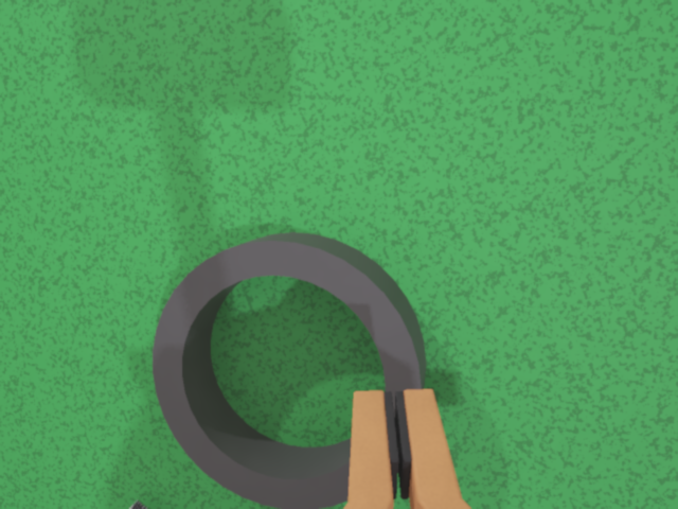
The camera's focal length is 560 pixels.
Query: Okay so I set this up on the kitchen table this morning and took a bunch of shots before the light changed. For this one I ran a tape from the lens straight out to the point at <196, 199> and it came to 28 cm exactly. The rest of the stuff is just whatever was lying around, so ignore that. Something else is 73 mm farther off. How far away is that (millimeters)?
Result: 353
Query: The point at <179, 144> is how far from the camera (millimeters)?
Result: 277
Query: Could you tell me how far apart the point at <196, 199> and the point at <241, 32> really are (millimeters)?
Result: 83
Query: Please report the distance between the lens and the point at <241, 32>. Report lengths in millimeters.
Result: 262
